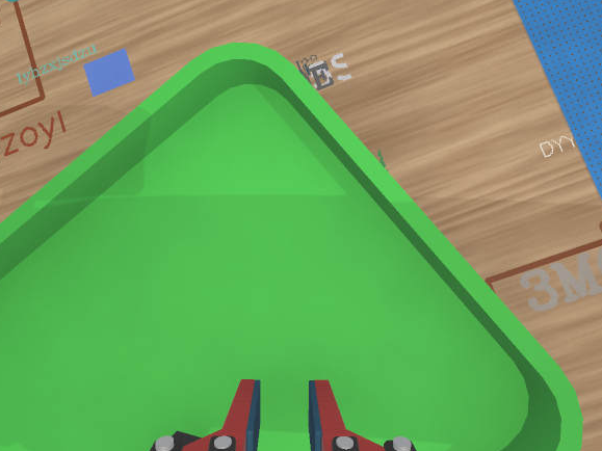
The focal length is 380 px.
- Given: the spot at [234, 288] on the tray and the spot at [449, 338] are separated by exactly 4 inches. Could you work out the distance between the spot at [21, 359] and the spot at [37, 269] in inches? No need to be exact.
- Roughly 2 inches.
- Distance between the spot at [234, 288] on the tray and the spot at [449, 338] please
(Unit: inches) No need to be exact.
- 4 inches.
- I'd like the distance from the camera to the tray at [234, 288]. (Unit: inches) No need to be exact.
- Roughly 7 inches.
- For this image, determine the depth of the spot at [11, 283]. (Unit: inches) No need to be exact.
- Roughly 8 inches.
